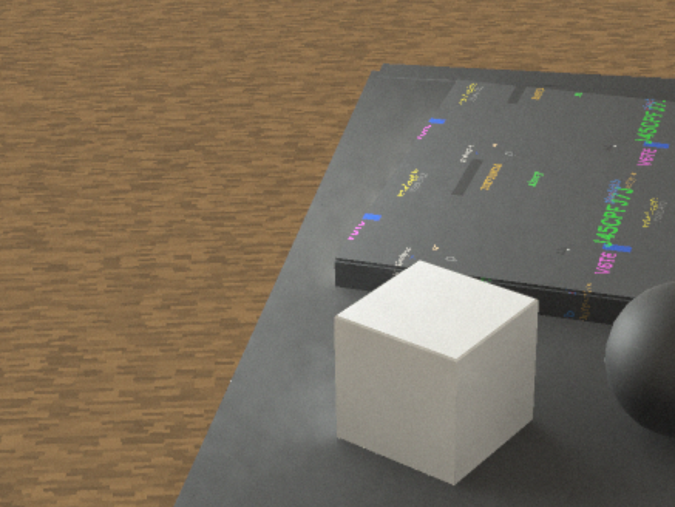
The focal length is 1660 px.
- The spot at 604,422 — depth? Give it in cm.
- 46.1 centimetres
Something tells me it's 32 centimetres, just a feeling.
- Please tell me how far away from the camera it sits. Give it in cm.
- 46.1 centimetres
